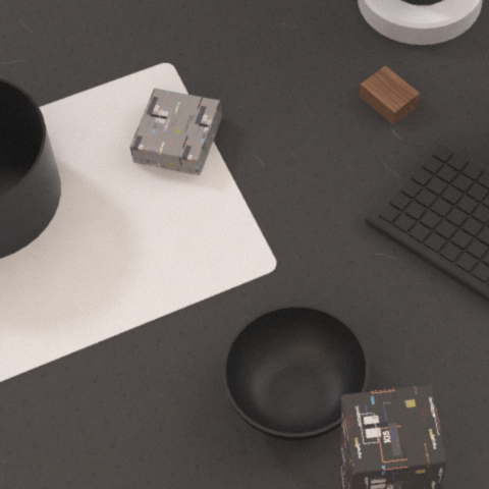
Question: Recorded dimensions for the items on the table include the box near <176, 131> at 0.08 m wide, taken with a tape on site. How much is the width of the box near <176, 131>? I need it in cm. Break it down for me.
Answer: Real size = 8.0 cm (as stated)
There's nothing to calculate: the width is 8.0 cm.
